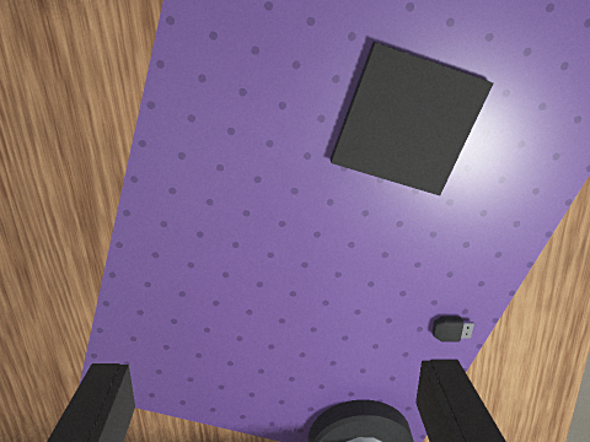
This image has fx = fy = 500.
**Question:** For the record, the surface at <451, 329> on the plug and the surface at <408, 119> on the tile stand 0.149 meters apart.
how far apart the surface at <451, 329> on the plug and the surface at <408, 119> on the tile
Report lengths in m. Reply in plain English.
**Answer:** 0.149 meters, as you mentioned.

